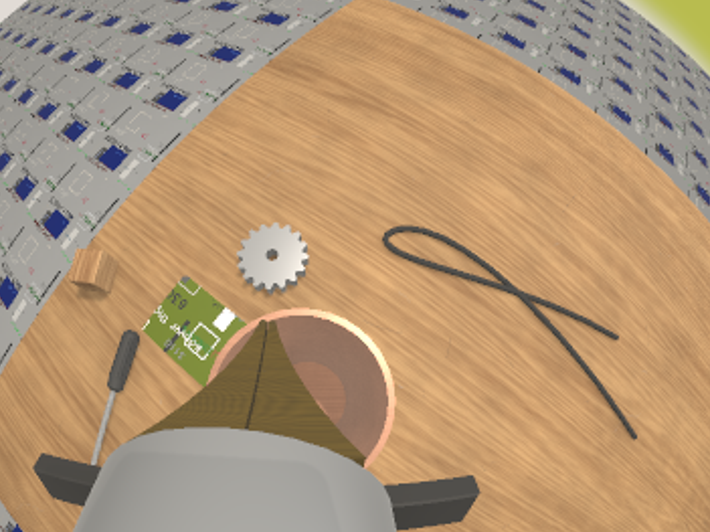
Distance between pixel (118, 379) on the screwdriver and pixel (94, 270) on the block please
8.3cm
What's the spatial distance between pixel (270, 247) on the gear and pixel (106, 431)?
18.7cm
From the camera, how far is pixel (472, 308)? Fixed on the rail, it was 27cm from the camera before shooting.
27cm
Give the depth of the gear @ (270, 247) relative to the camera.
26cm
